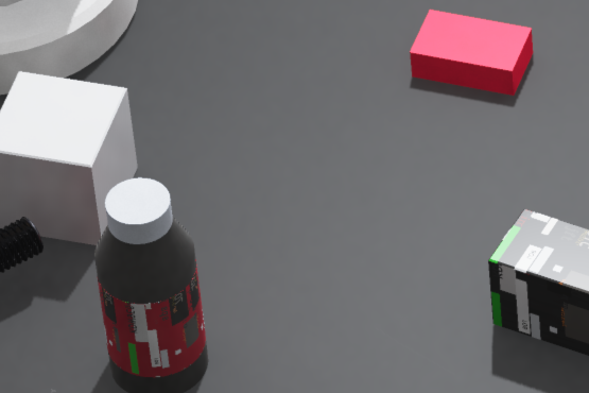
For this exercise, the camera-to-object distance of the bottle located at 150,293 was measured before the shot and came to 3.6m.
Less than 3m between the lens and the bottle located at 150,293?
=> no
